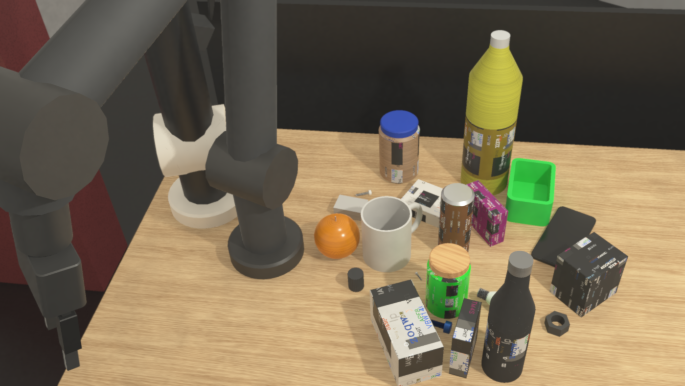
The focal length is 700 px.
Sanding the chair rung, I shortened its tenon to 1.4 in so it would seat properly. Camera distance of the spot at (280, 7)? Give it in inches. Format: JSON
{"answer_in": 59.1}

